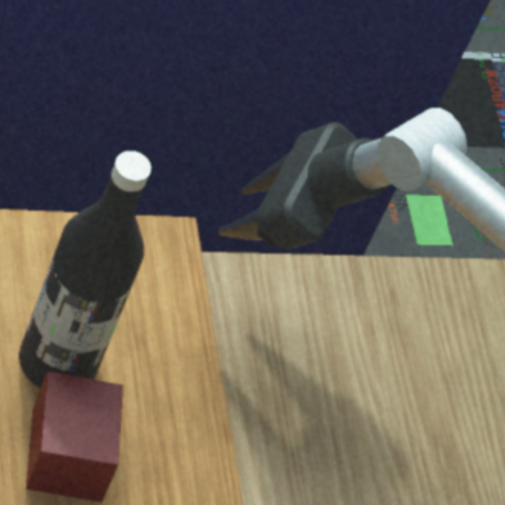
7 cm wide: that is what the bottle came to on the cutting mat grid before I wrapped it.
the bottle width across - 7 cm.
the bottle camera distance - 265 cm.
